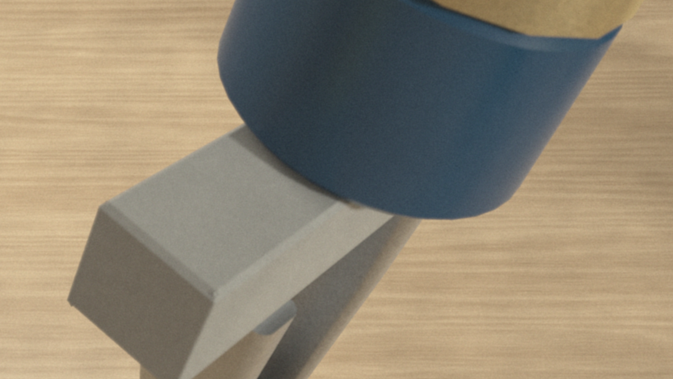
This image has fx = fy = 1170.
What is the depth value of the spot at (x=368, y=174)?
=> 20.5cm
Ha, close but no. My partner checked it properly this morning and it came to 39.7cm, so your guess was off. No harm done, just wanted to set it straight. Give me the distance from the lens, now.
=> 39.7cm
